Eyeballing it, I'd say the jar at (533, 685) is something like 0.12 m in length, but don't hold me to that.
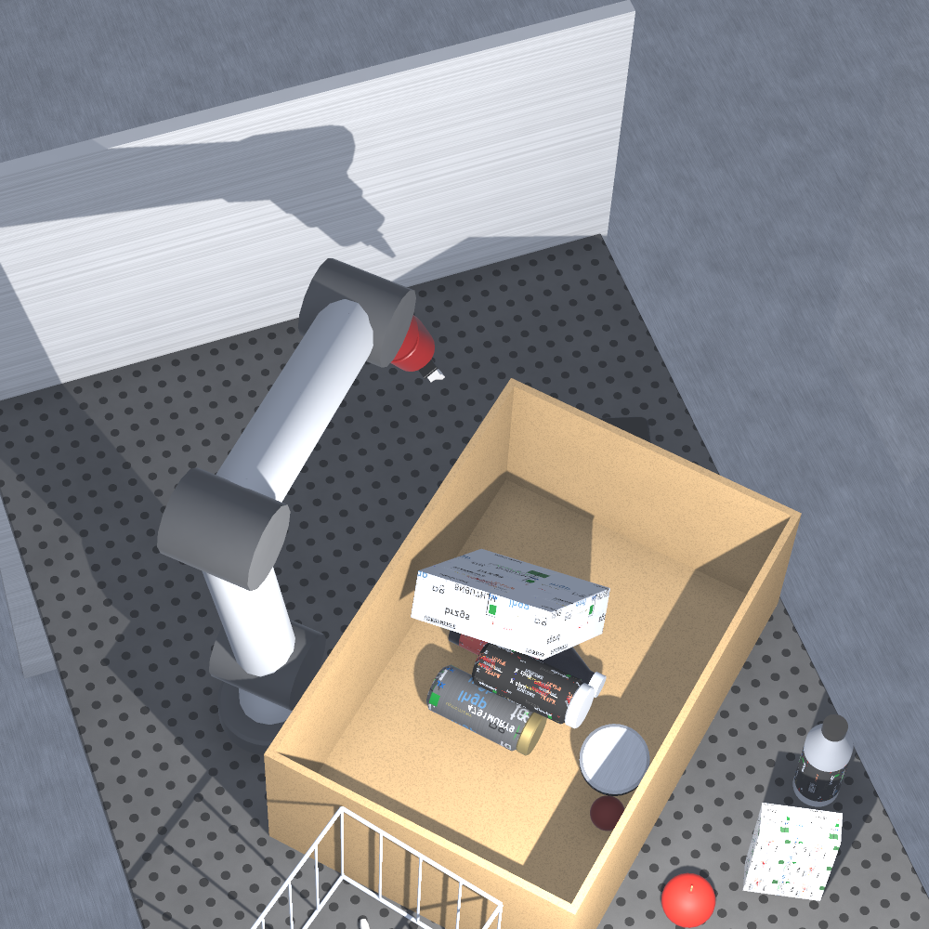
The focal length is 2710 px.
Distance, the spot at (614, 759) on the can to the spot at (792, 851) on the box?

0.25 m

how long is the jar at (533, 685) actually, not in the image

0.15 m

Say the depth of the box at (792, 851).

3.15 m

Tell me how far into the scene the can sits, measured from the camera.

3.26 m

